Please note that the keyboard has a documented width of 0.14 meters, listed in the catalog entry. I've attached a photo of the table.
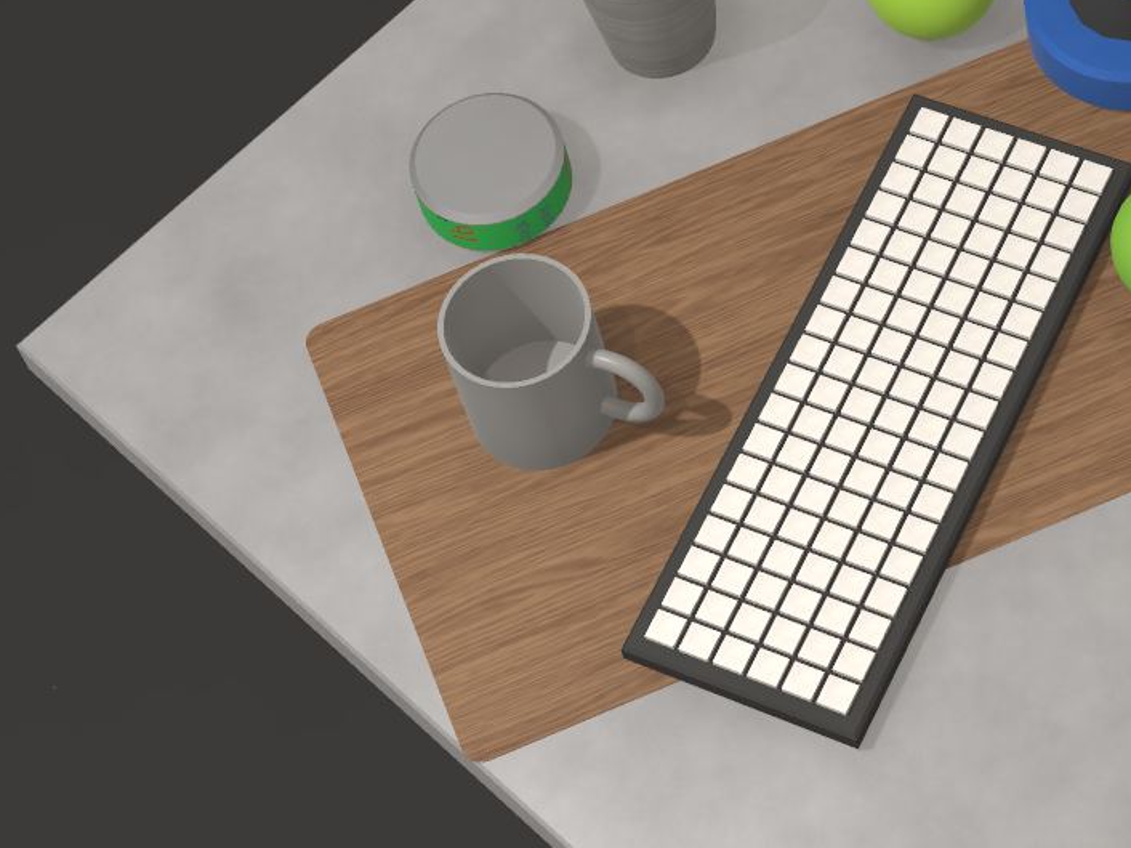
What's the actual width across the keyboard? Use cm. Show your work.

True size ~ 14.0 cm (your figure)
There's nothing to calculate: the width is 14.0 cm.
